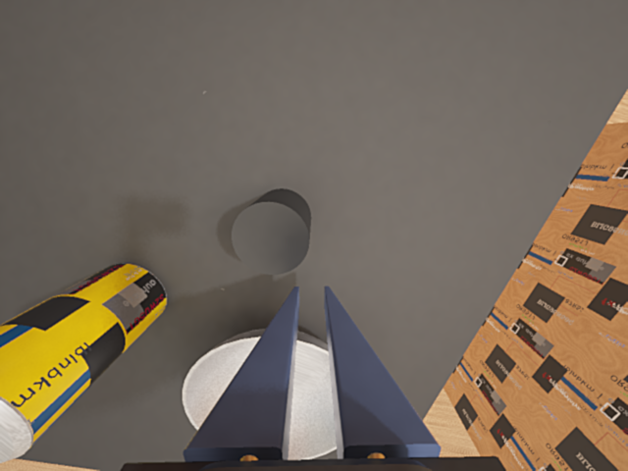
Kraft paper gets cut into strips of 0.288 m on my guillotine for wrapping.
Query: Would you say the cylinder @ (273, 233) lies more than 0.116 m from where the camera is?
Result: yes
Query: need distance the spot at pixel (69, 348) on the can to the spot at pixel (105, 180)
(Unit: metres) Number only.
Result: 0.129
